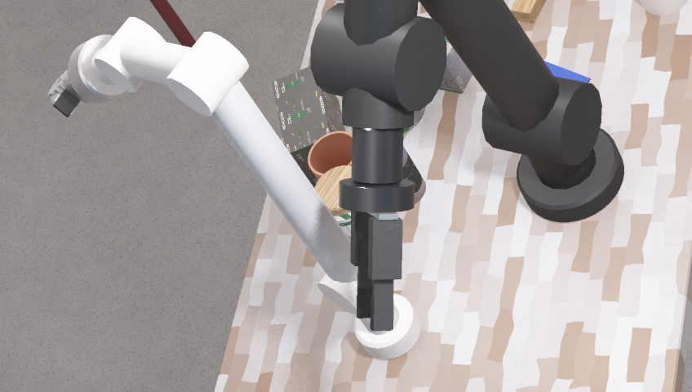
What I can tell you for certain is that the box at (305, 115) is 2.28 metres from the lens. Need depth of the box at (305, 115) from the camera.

2.28 metres

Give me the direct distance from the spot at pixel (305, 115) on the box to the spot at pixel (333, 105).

~0.06 metres

